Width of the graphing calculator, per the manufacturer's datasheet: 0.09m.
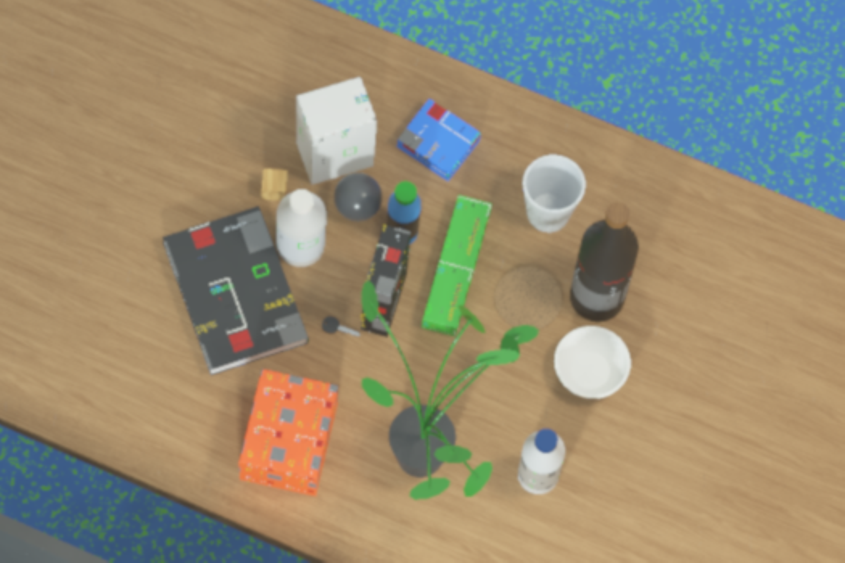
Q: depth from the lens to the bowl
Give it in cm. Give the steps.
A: Real span: about 9.7 cm
Opposite edges: (556, 362), (628, 362)
Span in the image = 628 - 556 = 72 px
Focal length: about 3340 px
Depth = focal length * real span / span in the image = 3340 * 9.7 / 72 = 450.0 cm
